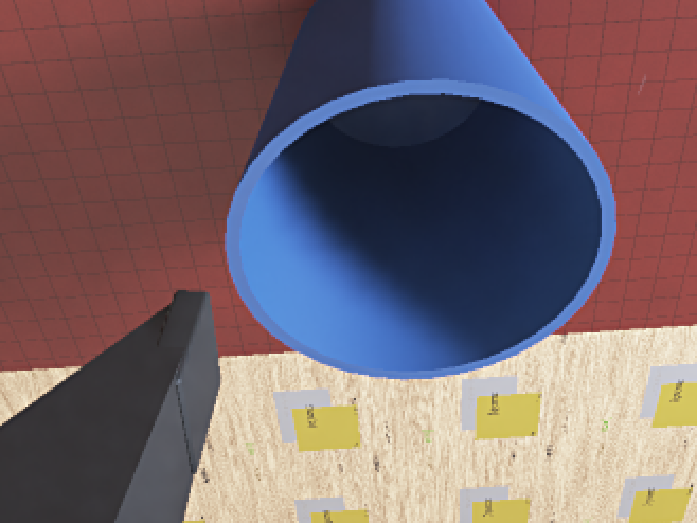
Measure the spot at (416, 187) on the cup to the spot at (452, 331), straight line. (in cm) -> 5.2 centimeters.
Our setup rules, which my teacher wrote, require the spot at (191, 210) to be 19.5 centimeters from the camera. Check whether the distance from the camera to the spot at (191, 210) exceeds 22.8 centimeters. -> Yes.
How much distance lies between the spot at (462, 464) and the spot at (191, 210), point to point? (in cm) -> 166.3 centimeters.
